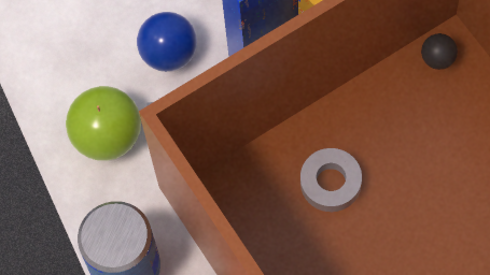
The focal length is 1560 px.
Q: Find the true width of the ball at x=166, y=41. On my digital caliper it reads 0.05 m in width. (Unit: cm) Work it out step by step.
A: True span ≈ 5.0 cm (from the question)
Answer: 5.0 cm
